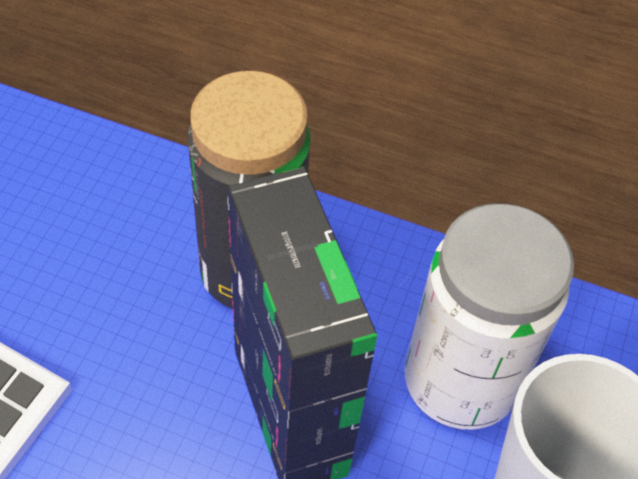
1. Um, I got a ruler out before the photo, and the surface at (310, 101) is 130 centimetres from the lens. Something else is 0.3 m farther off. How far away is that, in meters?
1.6 m
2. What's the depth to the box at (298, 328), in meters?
0.335 m
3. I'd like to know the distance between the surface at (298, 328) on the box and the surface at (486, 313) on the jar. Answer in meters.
0.081 m
